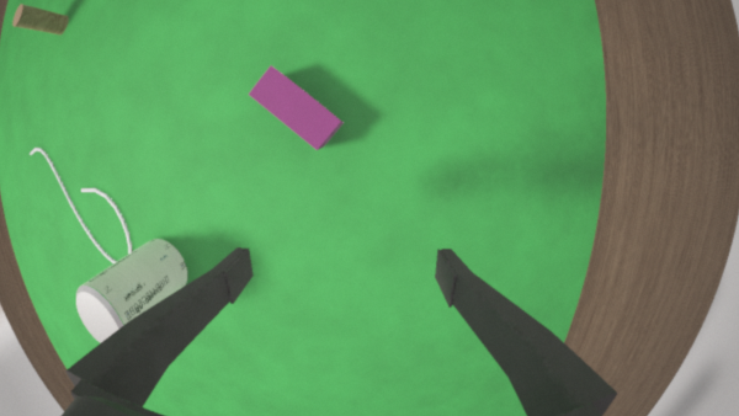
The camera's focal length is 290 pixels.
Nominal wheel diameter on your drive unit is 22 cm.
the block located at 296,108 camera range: 20.3 cm
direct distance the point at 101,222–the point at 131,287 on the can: 16 cm
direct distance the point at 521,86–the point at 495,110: 3.9 cm
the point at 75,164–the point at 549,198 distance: 57 cm
